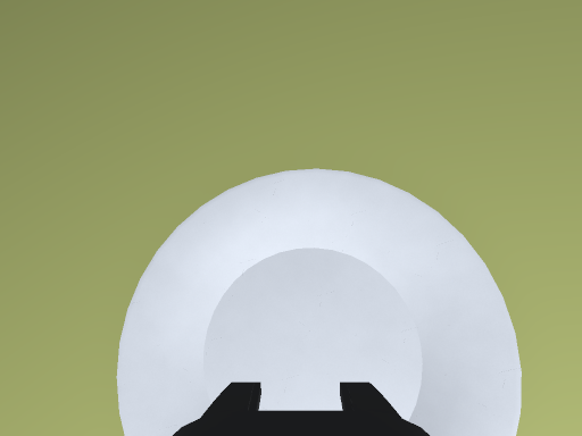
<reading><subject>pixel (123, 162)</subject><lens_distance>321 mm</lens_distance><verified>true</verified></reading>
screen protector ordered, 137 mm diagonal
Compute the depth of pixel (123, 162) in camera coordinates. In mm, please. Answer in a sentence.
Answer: That's 321 mm.
